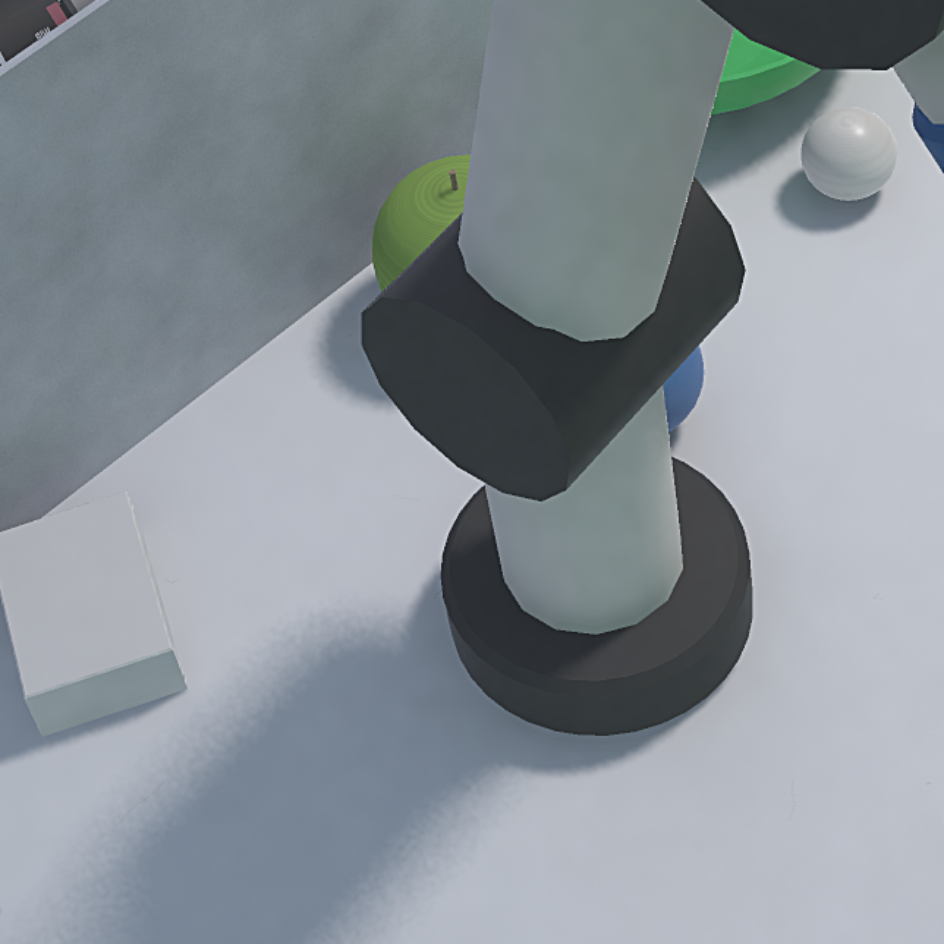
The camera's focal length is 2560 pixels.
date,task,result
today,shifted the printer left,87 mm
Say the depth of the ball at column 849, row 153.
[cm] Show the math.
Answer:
Physical size ≈ 3.9 cm
Edge pixels: (801, 153), (896, 153)
Apparent size = 896 - 801 = 95 px
Distance = focal length × physical size / apparent size = 2560 × 3.9 / 95 = 105.1 cm
